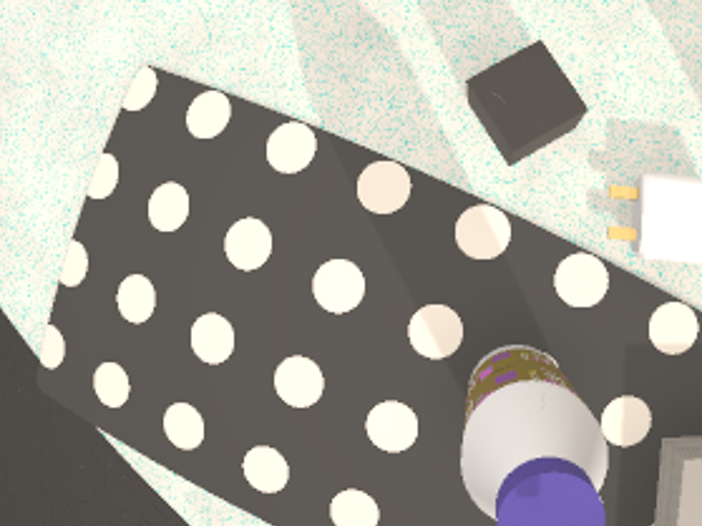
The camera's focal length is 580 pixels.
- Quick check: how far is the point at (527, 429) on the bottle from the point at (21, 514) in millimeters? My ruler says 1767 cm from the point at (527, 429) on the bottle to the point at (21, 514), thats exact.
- I think there's been a mix-up: it looks like 1767 mm, not 1767 cm.
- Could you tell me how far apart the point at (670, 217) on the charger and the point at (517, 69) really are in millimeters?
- About 107 mm.
